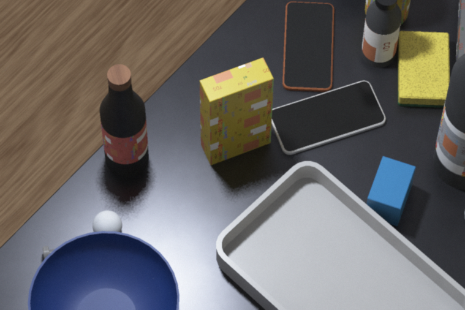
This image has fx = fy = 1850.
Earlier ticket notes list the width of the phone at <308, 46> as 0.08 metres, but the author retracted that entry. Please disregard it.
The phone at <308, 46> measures 0.07 metres across.
